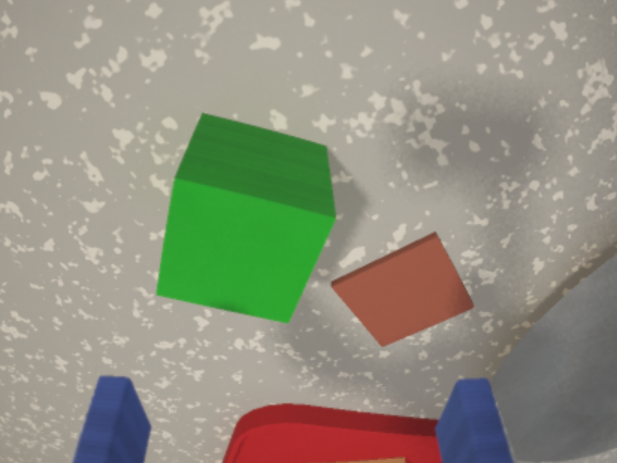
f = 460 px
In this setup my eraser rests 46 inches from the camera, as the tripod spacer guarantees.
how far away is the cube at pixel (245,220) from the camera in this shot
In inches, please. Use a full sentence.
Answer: The z-distance from the camera to the cube at pixel (245,220) is 4.9 inches.
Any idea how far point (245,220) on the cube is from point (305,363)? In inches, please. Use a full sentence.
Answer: A straight line from point (245,220) on the cube to point (305,363) would be 5.2 inches long.
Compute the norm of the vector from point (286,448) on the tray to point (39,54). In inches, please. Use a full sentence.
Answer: Between point (286,448) on the tray and point (39,54), the distance is 10.7 inches.
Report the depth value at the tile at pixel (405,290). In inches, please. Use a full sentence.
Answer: The z-distance from the camera to the tile at pixel (405,290) is 7.9 inches.
